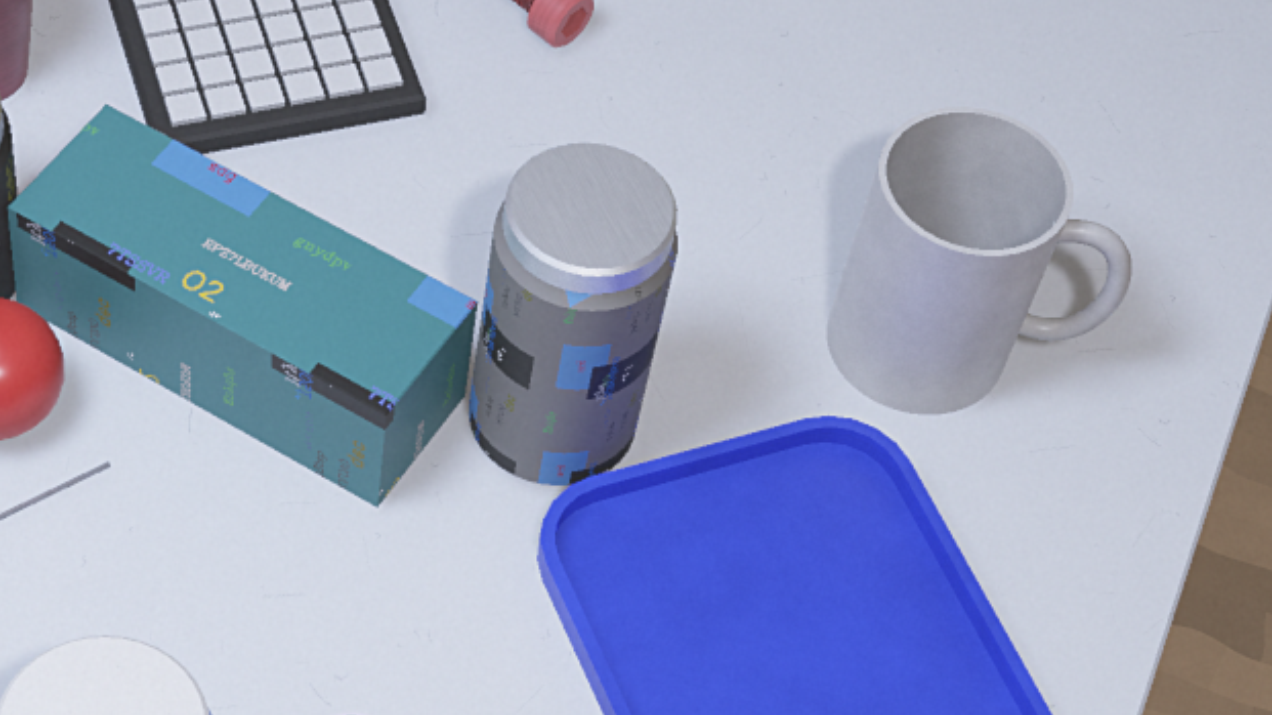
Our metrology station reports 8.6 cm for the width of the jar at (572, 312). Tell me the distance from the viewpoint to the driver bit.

135 cm

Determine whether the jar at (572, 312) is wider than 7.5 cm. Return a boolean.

true

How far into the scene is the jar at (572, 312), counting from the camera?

123.8 cm

